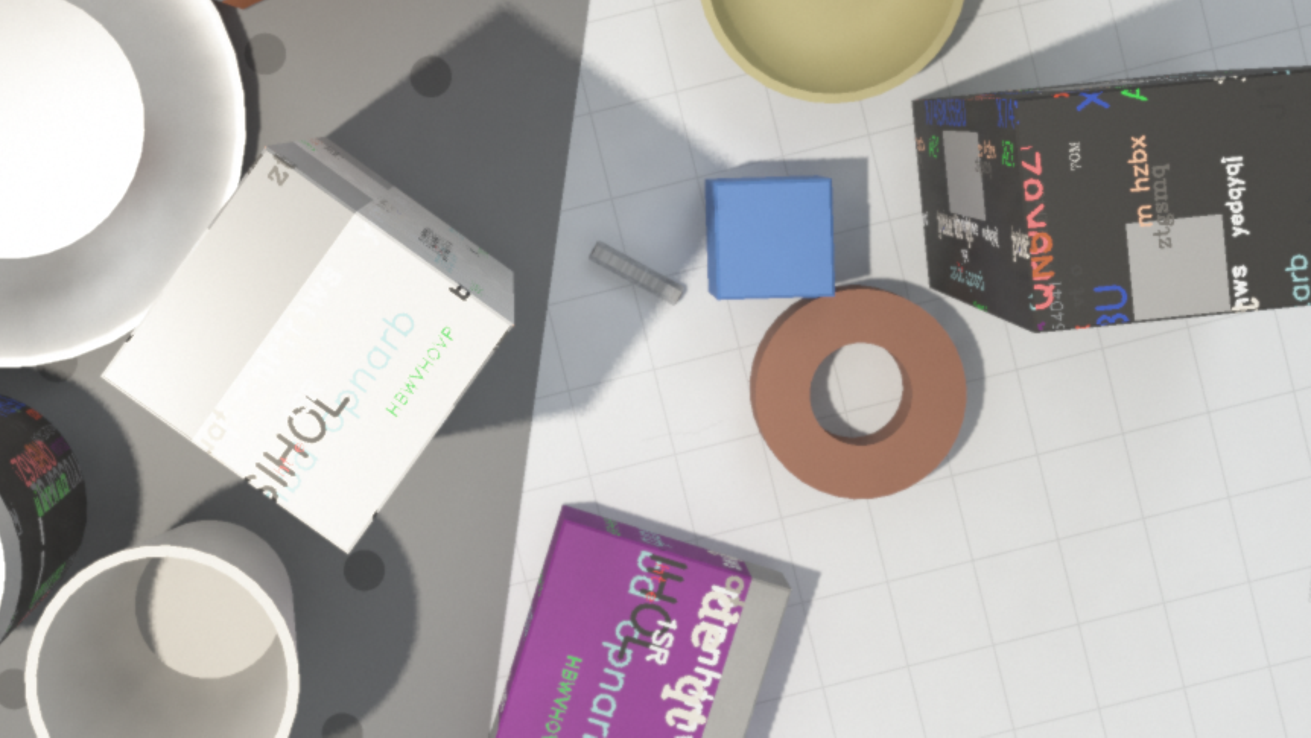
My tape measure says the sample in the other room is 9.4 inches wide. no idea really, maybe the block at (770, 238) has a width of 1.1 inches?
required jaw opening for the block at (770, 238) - 1.5 inches
